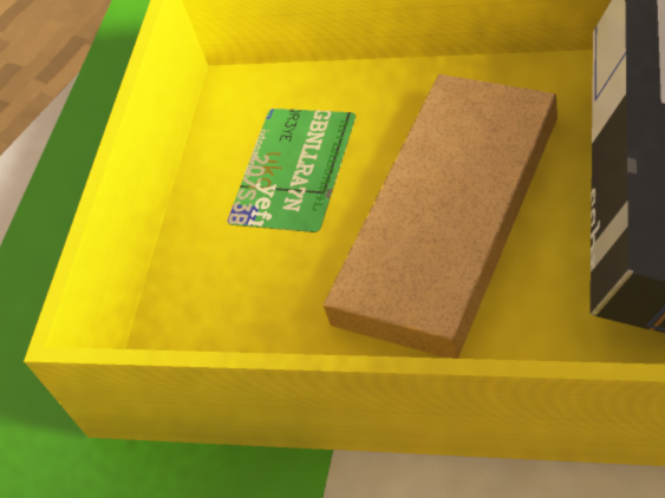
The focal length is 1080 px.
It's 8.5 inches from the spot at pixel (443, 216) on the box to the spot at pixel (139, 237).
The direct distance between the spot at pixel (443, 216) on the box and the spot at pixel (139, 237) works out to 8.5 inches.
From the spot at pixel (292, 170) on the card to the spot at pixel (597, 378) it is 12.9 inches.
